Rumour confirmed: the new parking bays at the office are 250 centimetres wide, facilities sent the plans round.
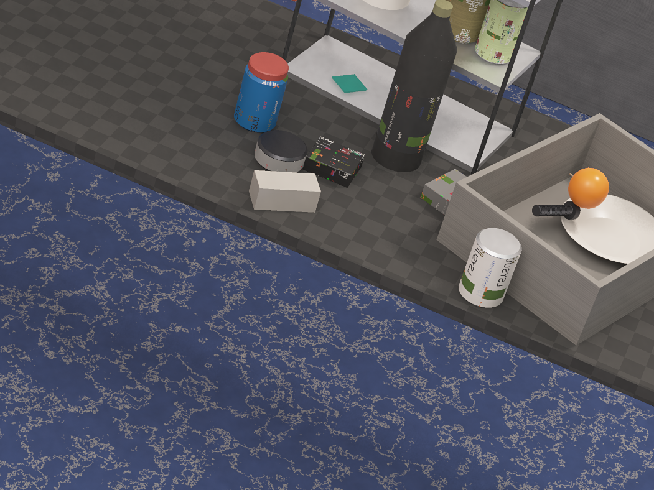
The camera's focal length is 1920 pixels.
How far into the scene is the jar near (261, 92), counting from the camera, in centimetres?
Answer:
321 centimeters
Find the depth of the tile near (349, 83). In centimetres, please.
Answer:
343 centimeters
